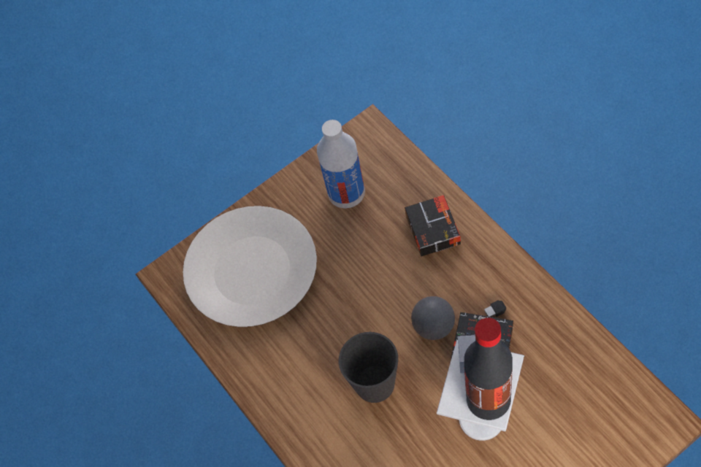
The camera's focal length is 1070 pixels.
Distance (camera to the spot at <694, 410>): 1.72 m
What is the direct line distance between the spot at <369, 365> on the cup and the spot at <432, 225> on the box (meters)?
0.19 m

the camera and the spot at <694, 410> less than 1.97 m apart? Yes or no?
yes

